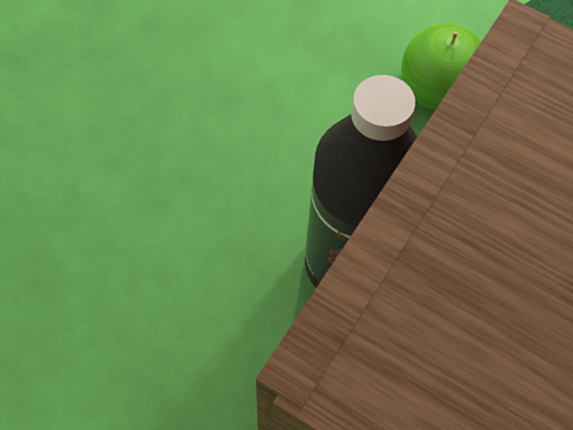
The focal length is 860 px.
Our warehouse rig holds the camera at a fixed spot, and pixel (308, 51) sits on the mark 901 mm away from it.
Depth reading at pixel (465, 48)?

~810 mm

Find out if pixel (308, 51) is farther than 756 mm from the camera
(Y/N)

Y

